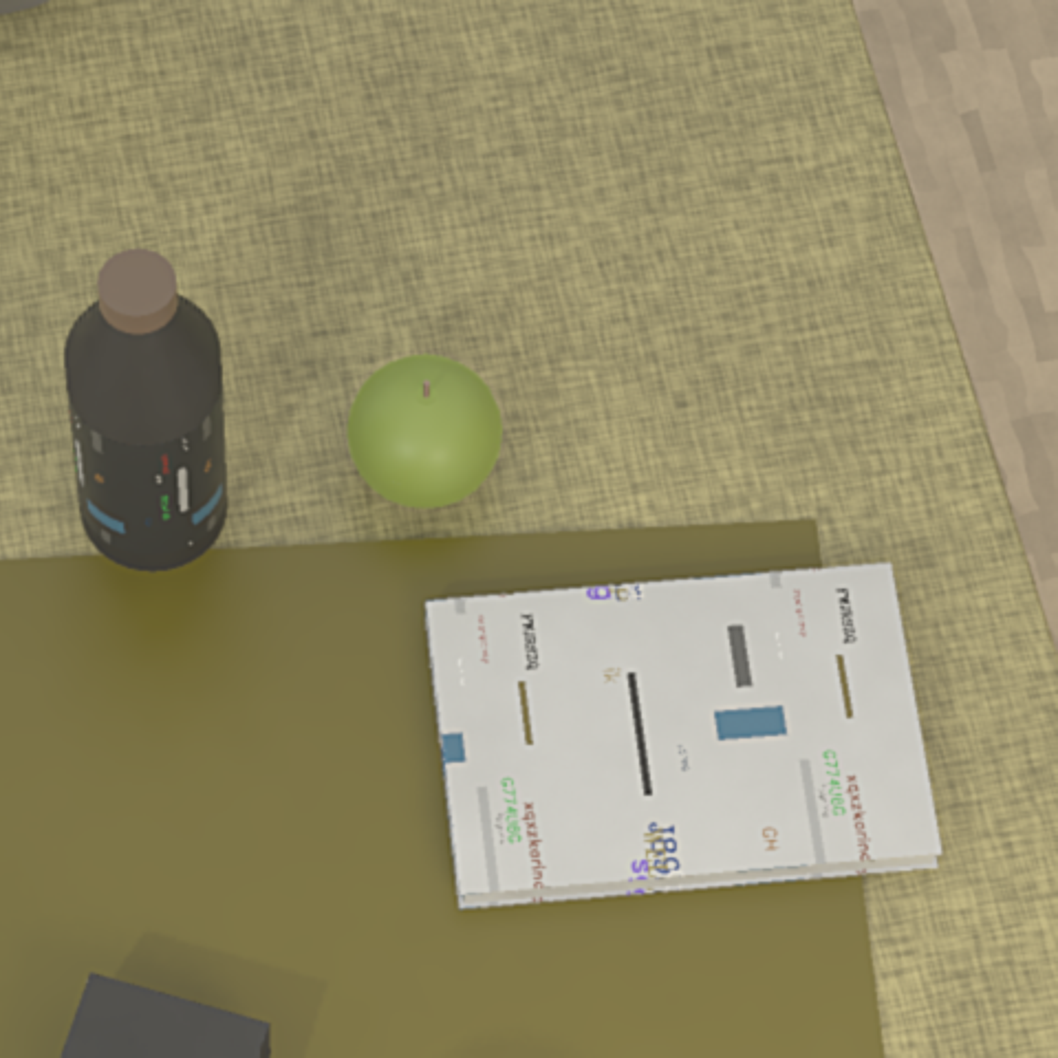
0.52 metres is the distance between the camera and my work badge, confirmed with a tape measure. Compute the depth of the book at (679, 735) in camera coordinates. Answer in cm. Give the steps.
Actual size ≈ 19.1 cm
Opposite edges: (442, 754), (916, 714)
Size in the image = sqrt((916 - 442)^2 + (754 - 714)^2) = 476 px
Focal length ≈ 4200 px
Distance = focal length * actual size / size in the image = 4200 * 19.1 / 476 = 168.5 cm
